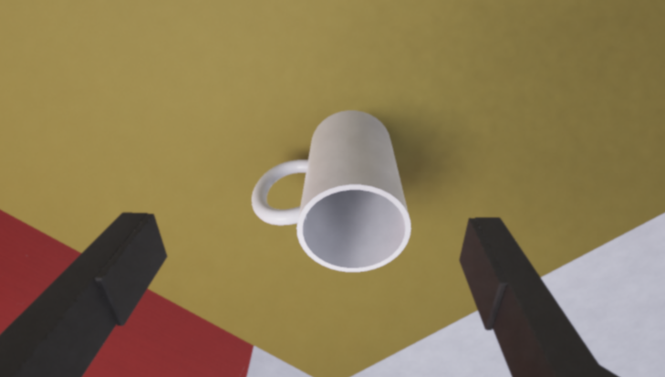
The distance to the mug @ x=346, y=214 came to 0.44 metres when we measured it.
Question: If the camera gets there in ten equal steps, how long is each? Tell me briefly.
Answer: That comes to 0.044 metres.

